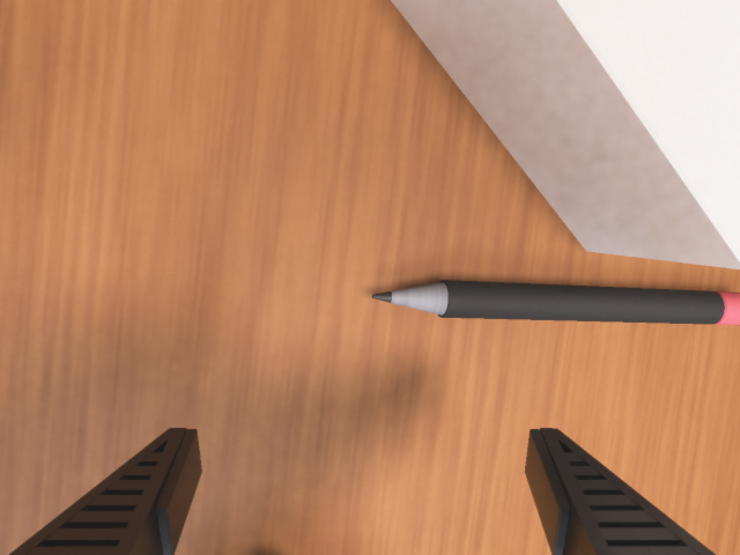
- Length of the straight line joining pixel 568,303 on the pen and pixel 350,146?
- 0.079 m.
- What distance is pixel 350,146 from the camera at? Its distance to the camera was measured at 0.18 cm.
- That 0.18 cm doesn't fit this picture. I'd estimate 0.184 m.
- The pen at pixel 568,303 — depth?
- 0.196 m.
